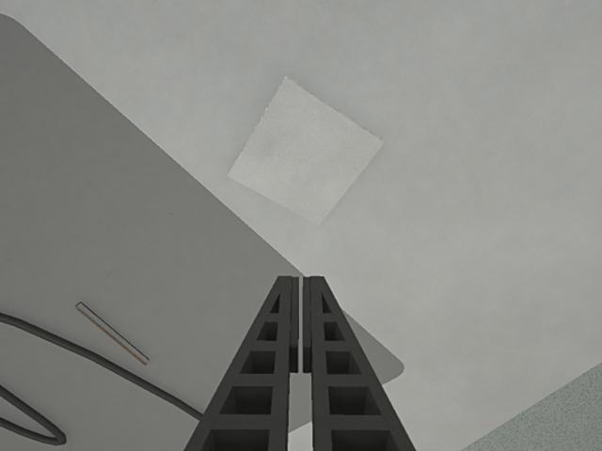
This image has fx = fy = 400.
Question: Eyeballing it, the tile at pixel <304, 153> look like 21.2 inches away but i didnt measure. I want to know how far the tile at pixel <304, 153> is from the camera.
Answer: 8.1 inches.

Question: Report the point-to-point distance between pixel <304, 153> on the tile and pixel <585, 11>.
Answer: 5.6 inches.

